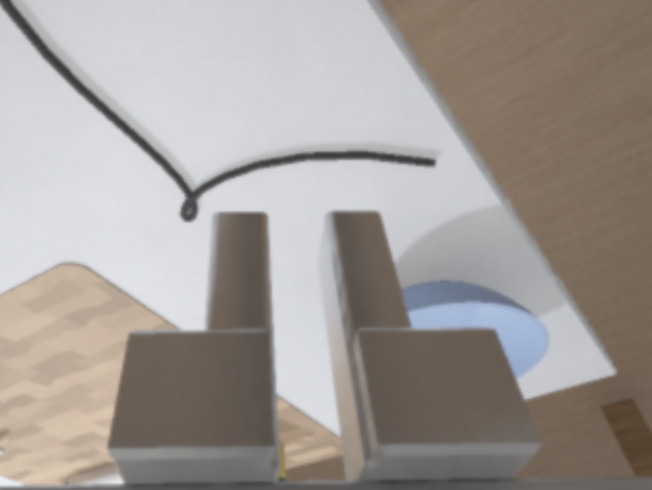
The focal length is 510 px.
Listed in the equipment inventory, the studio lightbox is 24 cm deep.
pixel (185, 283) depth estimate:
29 cm
